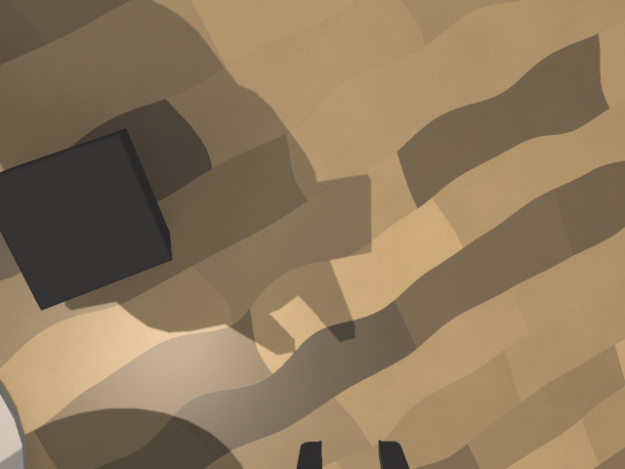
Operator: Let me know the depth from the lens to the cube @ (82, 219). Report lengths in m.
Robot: approximately 0.126 metres
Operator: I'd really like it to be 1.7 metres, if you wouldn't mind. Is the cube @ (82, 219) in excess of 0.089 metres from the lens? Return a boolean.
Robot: true
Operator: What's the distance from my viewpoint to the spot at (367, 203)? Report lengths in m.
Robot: approximately 0.176 metres
